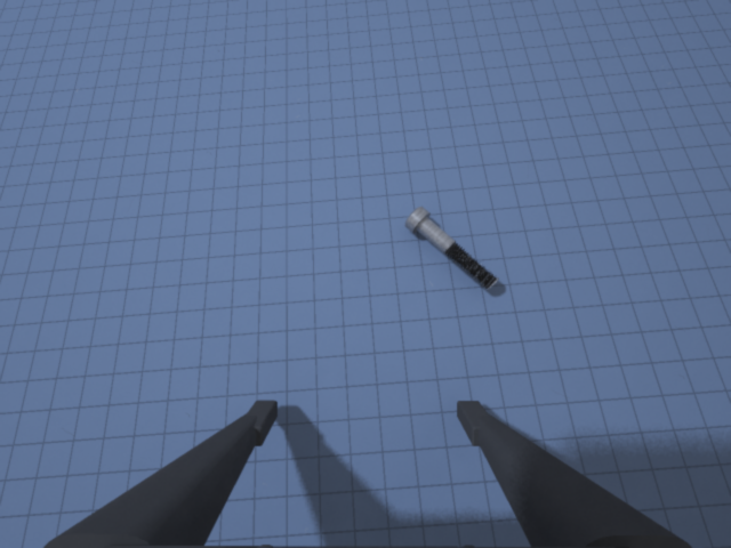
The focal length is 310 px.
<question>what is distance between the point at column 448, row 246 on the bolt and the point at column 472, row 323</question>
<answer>about 36 millimetres</answer>
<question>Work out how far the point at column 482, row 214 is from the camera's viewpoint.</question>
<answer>about 154 millimetres</answer>
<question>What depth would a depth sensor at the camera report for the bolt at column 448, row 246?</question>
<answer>about 140 millimetres</answer>
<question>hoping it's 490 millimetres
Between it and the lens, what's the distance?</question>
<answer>about 140 millimetres</answer>
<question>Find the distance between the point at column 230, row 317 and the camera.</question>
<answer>about 144 millimetres</answer>
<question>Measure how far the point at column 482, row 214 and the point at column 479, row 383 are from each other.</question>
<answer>about 80 millimetres</answer>
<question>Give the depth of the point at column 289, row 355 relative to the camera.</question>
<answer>about 138 millimetres</answer>
